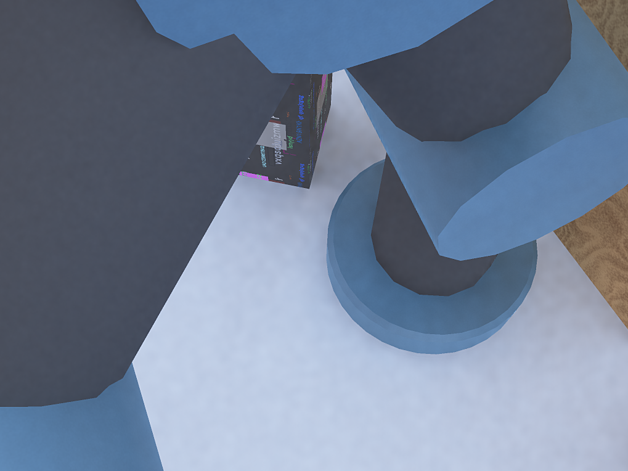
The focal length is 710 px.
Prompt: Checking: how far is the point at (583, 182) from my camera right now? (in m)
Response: About 0.315 metres

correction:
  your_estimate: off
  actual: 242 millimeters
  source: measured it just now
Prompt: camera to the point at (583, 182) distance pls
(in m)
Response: 0.242 metres

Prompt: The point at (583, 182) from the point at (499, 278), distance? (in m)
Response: About 0.127 metres

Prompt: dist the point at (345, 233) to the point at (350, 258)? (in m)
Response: About 0.014 metres

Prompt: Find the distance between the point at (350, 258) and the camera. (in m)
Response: About 0.367 metres

